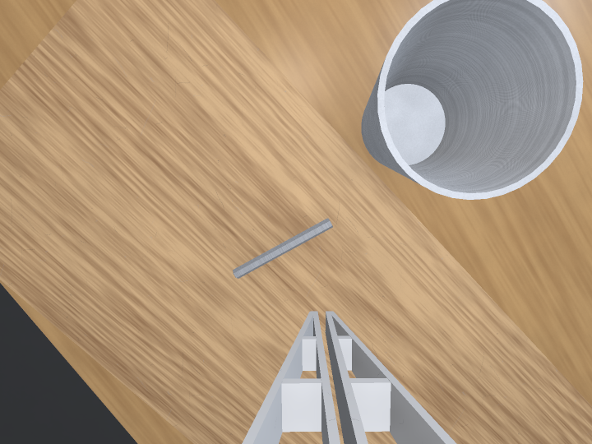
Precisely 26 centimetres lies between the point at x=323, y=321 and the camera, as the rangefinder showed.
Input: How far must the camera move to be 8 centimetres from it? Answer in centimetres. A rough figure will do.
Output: 18 centimetres
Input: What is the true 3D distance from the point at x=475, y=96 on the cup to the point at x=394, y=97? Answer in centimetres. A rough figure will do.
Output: roughly 5 centimetres
